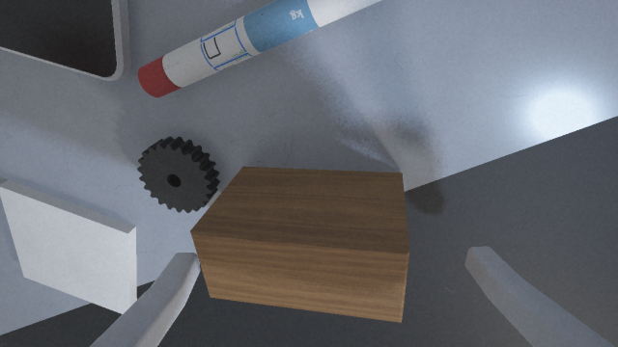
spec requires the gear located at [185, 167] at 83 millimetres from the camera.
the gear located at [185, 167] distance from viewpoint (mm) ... 155
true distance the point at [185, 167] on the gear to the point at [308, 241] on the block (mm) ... 80
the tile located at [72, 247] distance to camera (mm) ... 208
